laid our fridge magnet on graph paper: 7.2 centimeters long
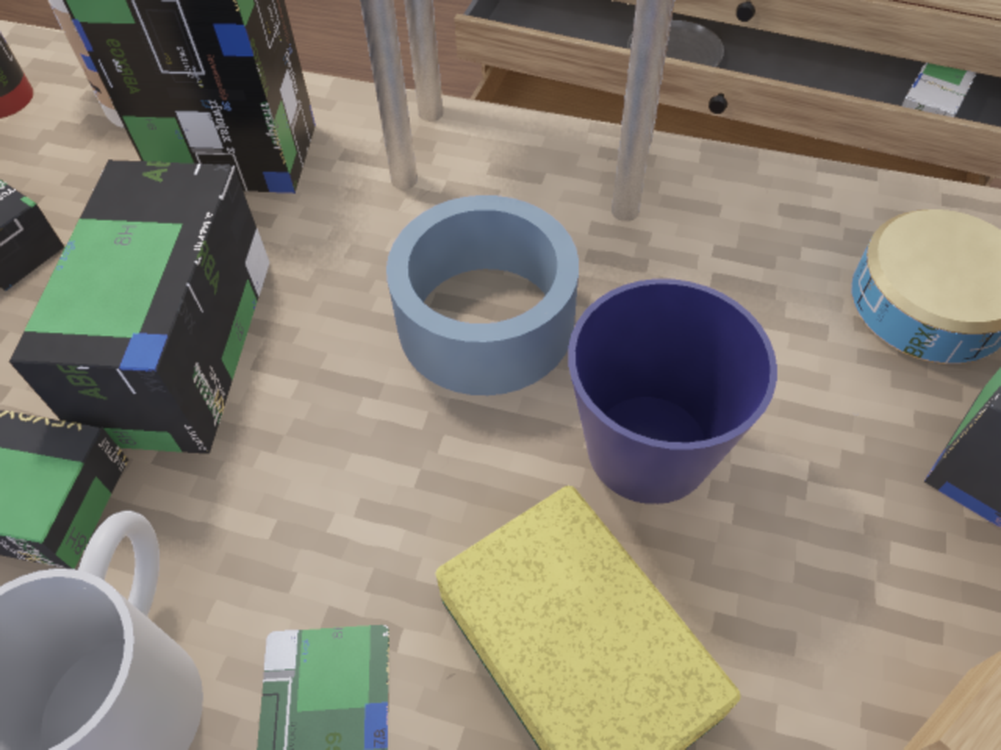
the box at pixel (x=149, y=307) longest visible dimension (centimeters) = 13.9
